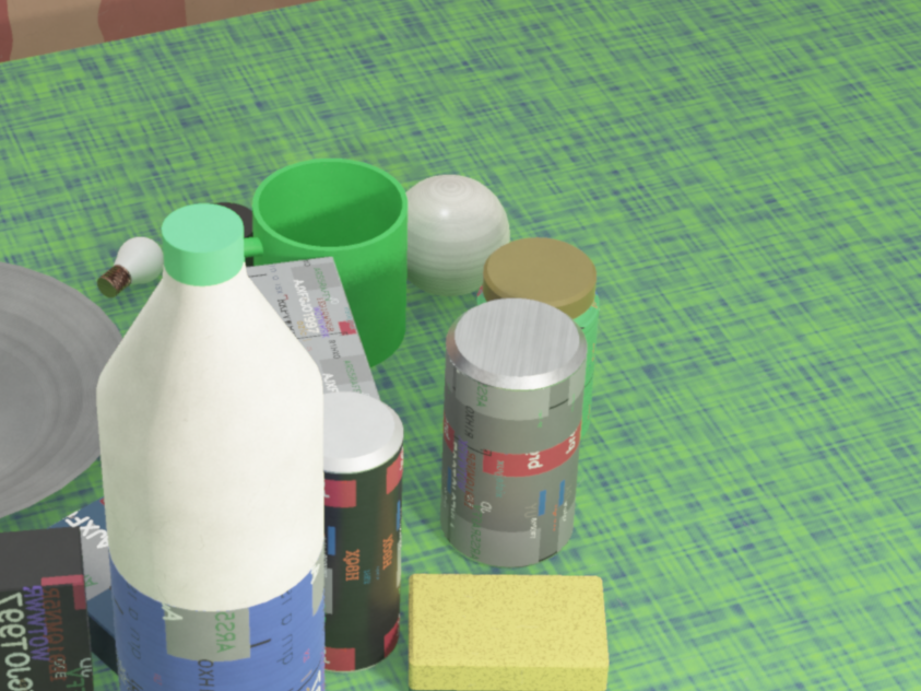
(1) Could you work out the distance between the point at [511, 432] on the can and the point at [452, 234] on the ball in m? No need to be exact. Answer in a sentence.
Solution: The distance from the point at [511, 432] on the can to the point at [452, 234] on the ball is 0.21 m.
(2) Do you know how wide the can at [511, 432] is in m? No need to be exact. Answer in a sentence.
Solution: The can at [511, 432] has a width of 0.06 m.
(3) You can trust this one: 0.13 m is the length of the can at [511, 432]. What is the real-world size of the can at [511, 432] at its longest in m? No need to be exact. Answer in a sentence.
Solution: The longest visible dimension of the can at [511, 432] is 0.13 m.
